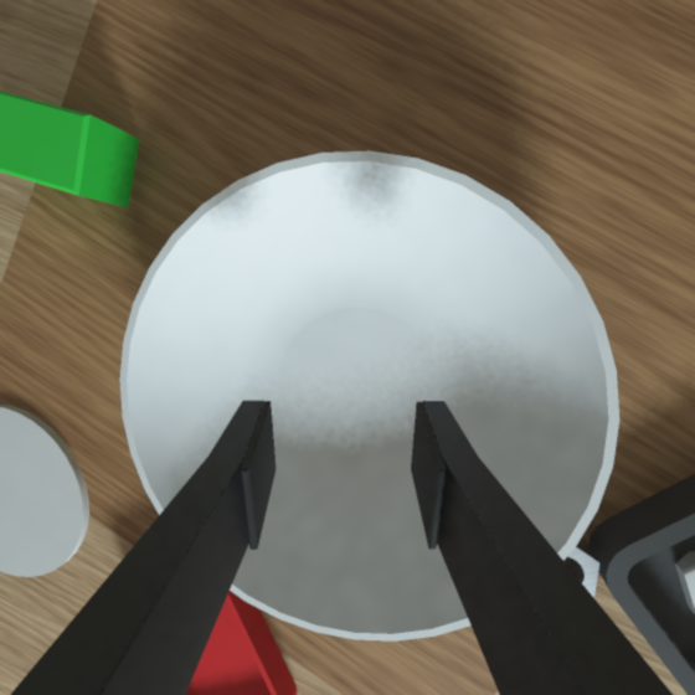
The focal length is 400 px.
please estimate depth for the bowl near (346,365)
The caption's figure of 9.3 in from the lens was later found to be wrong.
Looks like 6.9 in.

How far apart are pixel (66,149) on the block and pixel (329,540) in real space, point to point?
Roughly 7.6 in in a straight line.

